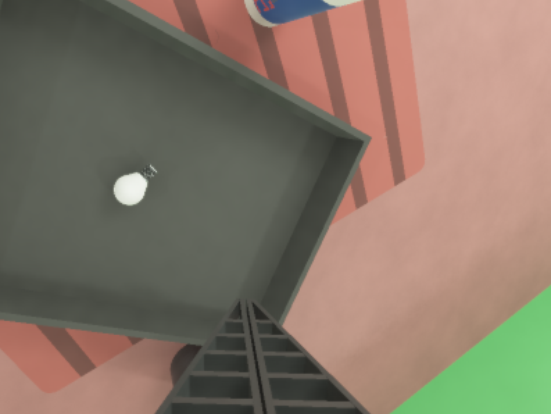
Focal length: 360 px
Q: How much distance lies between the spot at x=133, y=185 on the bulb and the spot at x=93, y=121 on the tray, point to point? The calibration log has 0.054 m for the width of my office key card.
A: 0.058 m
